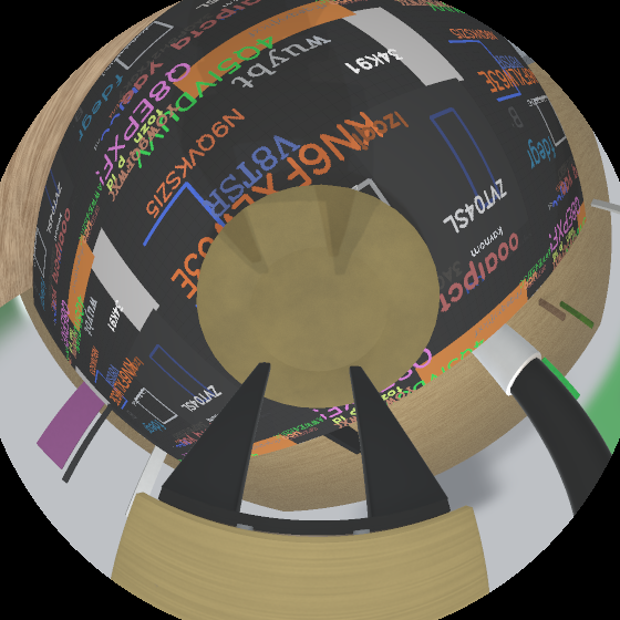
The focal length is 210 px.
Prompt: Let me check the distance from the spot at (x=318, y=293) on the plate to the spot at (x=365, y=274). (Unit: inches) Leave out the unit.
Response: 1.6

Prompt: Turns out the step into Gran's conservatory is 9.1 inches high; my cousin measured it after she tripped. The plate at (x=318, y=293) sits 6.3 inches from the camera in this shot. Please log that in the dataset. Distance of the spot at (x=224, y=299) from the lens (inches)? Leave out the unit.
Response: 6.1

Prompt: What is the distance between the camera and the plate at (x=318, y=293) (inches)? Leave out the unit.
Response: 6.3

